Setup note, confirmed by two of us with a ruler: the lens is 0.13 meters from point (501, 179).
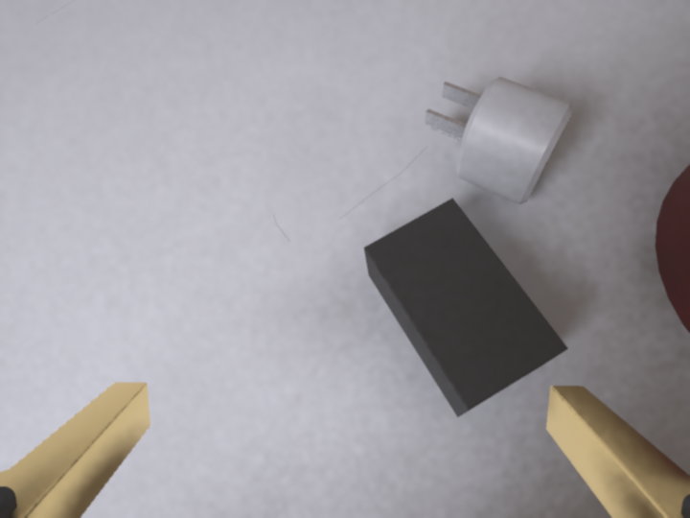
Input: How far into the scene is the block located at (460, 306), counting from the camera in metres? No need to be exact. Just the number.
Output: 0.11
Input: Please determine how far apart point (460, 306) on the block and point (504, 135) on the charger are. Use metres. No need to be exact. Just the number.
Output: 0.04
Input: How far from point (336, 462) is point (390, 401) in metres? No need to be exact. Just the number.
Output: 0.02
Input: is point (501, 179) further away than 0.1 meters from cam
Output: yep
